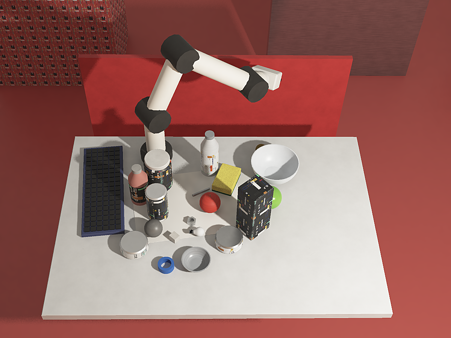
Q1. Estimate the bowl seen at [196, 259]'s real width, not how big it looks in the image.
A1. roughly 0.3 ft

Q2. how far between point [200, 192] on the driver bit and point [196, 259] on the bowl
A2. Around 0.8 ft, point to point.

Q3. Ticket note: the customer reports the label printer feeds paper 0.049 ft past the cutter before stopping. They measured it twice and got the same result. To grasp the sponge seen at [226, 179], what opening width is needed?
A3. Maybe 0.2 ft.

